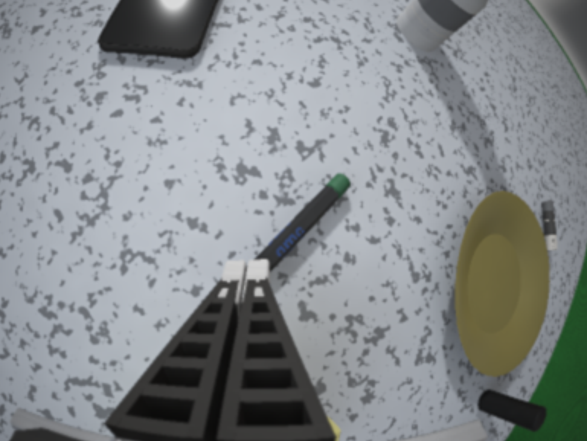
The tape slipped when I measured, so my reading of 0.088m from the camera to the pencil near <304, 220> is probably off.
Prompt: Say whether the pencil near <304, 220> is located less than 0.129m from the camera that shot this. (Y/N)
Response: N

